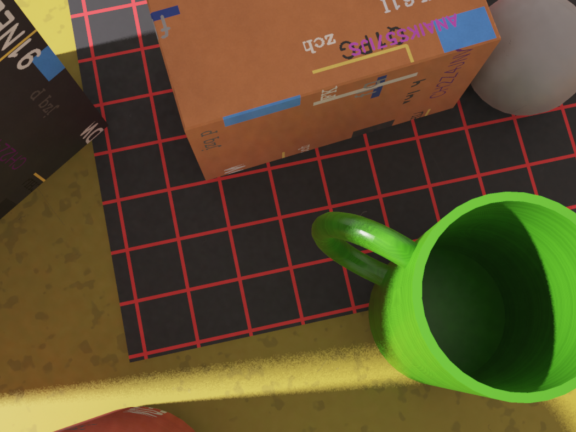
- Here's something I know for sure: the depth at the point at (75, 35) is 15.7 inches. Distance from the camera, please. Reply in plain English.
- 15.7 inches, going by the figure you gave.
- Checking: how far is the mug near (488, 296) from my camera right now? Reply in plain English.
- 14.5 inches.
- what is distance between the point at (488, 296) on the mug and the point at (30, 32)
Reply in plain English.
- I get 10 inches.
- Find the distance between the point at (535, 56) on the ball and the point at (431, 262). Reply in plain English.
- I get 4.5 inches.
